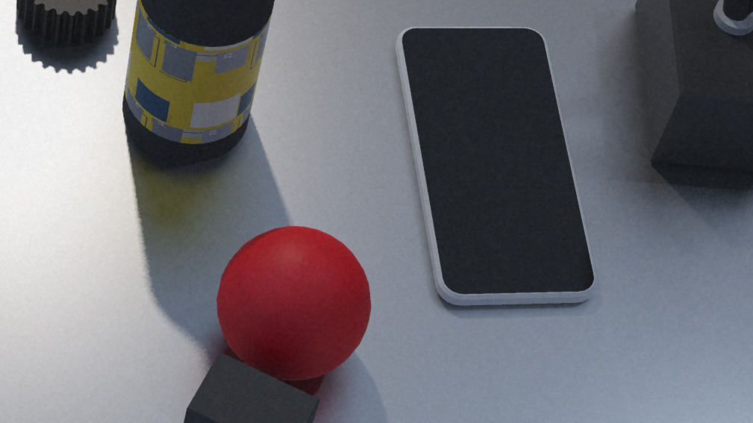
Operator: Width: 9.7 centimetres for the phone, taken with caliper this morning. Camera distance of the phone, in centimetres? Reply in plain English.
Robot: The range from the camera to the phone is 144.3 centimetres.
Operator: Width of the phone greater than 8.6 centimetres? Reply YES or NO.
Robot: YES
